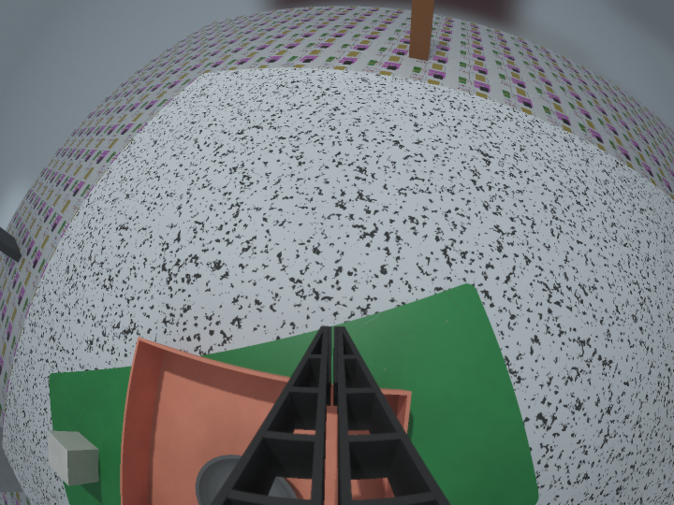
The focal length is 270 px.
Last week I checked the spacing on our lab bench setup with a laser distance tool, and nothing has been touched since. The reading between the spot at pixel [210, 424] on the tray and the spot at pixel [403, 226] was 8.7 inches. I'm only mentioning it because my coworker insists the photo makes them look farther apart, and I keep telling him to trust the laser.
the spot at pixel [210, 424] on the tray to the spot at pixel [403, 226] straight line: 8.7 inches
